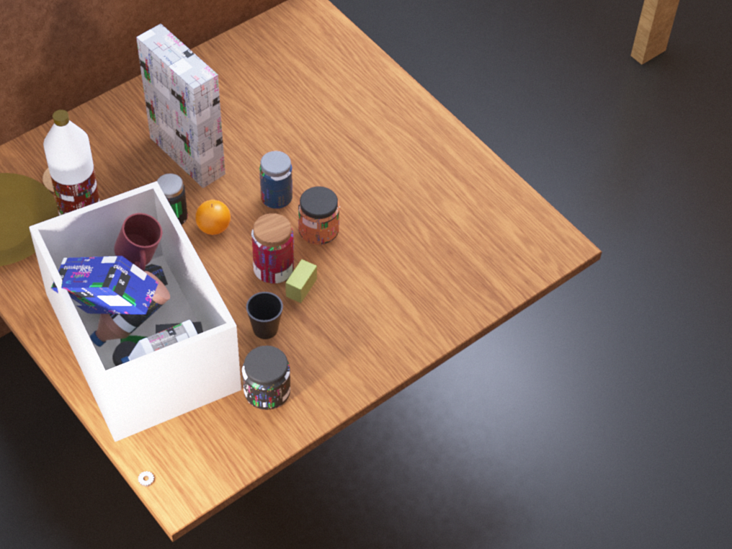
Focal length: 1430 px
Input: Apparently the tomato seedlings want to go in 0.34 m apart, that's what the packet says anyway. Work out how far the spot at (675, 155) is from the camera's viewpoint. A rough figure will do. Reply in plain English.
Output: The camera depth at the spot at (675, 155) is 4 m.
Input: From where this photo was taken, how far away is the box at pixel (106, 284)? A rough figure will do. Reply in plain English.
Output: The box at pixel (106, 284) is at a depth of 2.6 m.
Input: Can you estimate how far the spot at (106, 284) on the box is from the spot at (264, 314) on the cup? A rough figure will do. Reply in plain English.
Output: In the real scene, the spot at (264, 314) on the cup and the spot at (106, 284) on the box are separated by 0.4 m, point to point.
